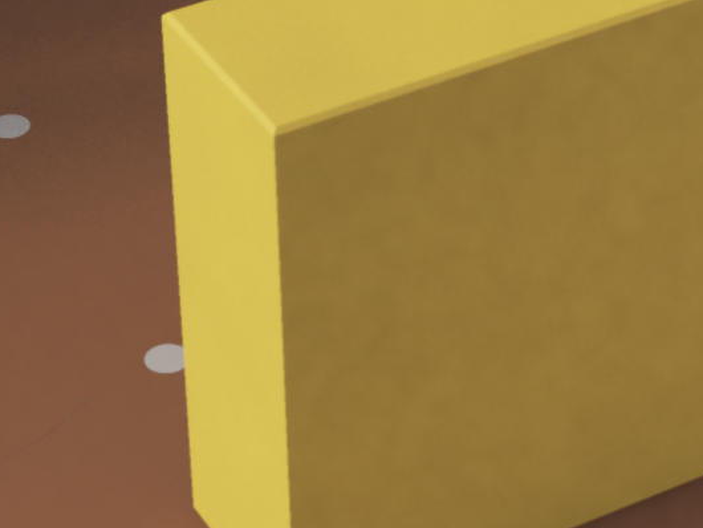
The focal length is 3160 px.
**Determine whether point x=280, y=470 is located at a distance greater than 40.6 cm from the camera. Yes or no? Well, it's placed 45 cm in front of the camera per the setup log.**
Yes.

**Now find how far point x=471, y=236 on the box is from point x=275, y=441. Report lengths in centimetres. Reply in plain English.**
I get 4.1 cm.

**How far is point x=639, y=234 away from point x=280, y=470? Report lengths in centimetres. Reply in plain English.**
Straight line: 6.2 cm.

